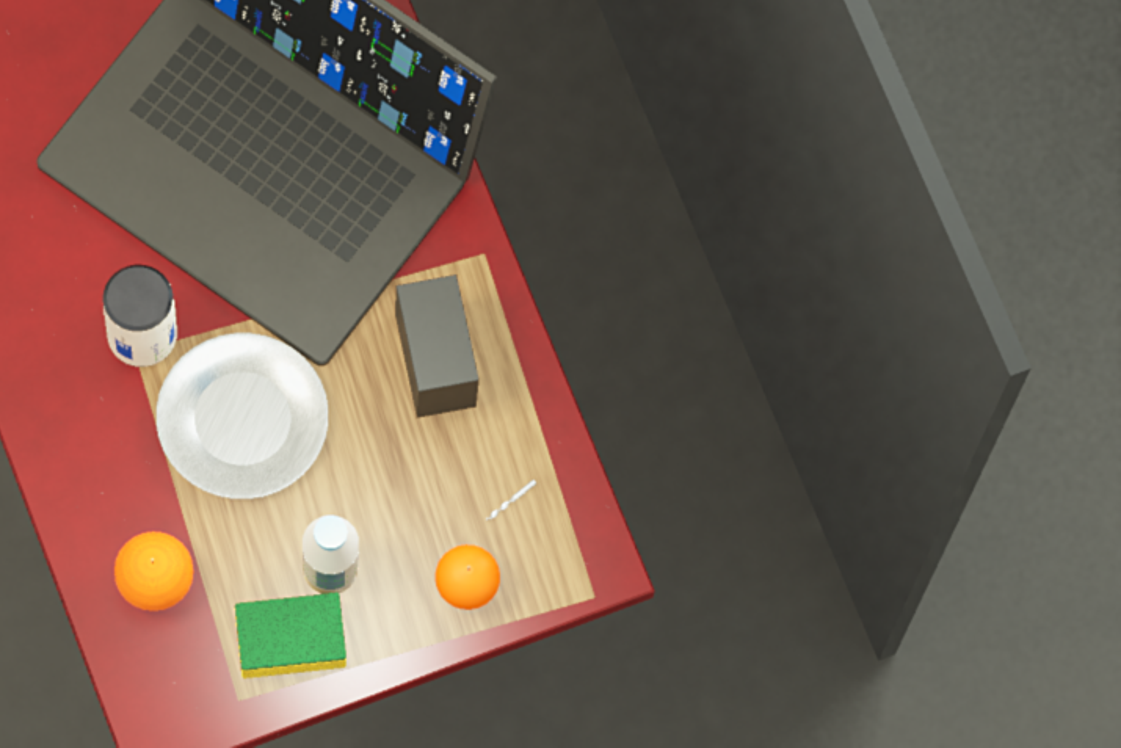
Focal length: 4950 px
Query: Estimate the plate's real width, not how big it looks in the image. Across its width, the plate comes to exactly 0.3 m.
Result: 0.3 m
